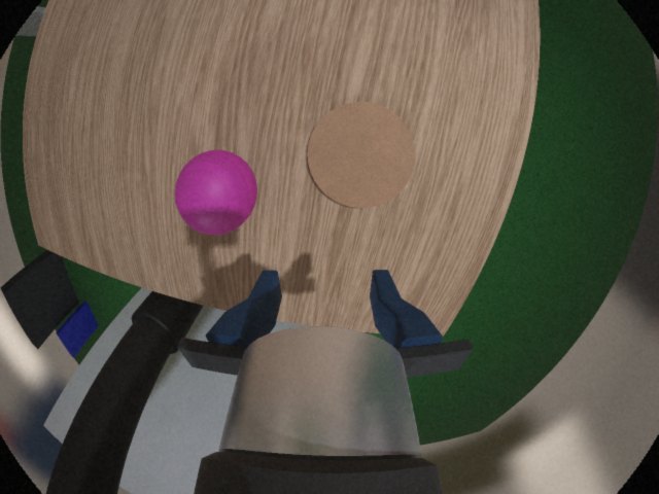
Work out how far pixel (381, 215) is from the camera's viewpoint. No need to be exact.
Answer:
About 21 cm.
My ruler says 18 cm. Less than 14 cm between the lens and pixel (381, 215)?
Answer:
Nope.
